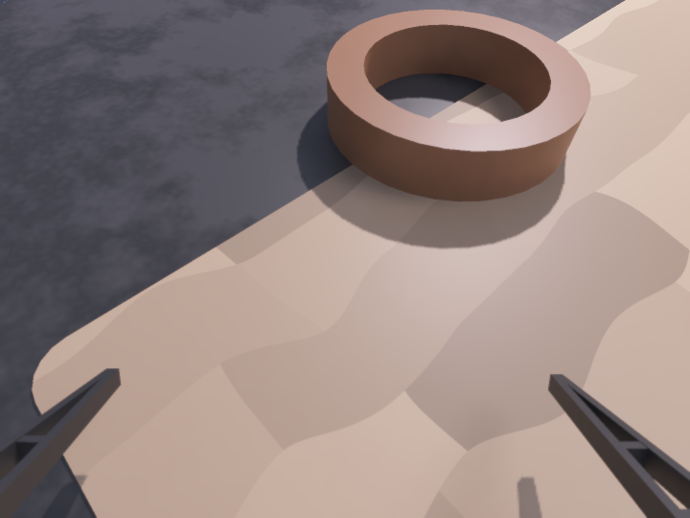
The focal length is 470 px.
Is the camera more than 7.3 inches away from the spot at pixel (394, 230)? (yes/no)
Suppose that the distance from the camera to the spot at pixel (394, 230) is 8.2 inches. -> Yes
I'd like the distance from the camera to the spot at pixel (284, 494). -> 5.6 inches
